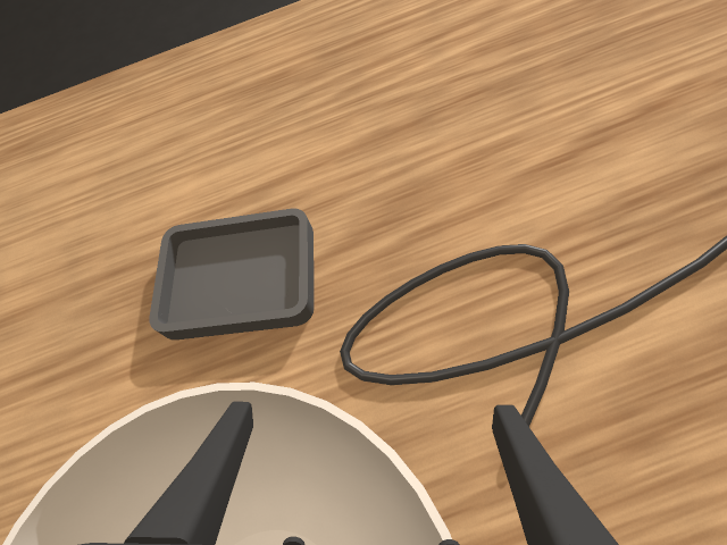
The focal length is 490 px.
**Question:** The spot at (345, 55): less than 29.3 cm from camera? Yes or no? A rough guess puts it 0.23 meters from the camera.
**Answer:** no

